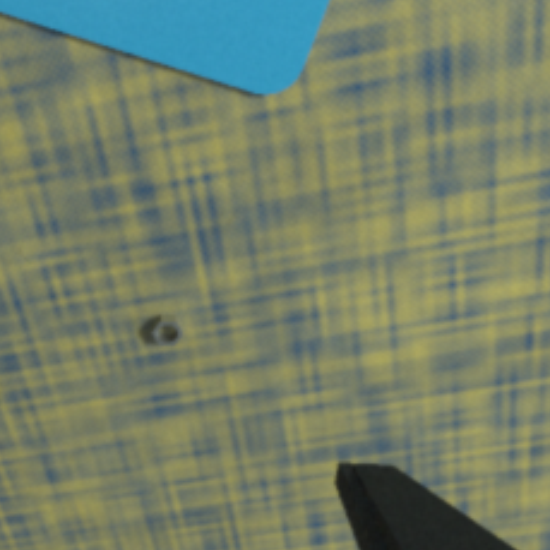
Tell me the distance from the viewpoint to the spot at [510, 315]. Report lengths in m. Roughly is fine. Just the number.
0.23
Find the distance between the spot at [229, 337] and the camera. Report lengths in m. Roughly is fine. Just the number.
0.21
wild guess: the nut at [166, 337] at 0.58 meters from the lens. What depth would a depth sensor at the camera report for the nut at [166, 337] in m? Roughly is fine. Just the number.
0.21
